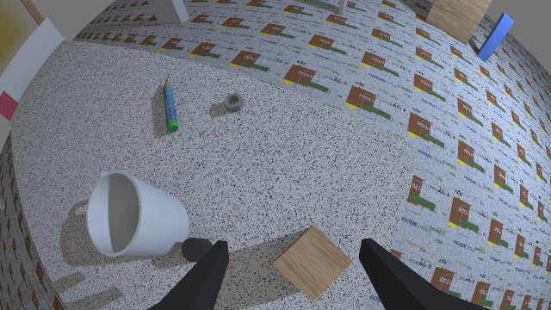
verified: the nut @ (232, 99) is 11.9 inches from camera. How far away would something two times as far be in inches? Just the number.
23.8
